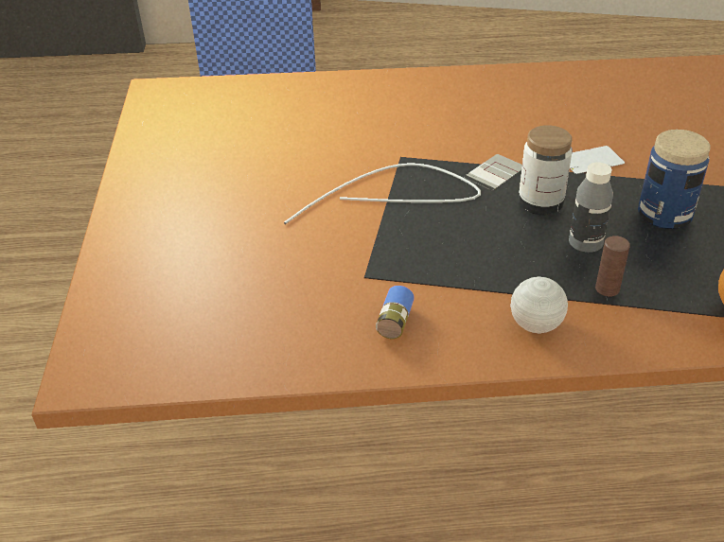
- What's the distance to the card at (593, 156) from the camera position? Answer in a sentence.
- In camera coordinates, the card at (593, 156) has a depth of 130.5 cm.
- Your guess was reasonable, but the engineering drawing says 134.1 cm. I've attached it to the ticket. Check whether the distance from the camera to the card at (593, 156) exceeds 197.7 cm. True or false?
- false
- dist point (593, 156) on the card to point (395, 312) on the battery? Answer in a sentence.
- The vector from point (593, 156) on the card to point (395, 312) on the battery has a length of 50.9 cm.
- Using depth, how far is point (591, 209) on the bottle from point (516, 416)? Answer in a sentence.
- The Euclidean distance from point (591, 209) on the bottle to point (516, 416) measures 107.2 cm.
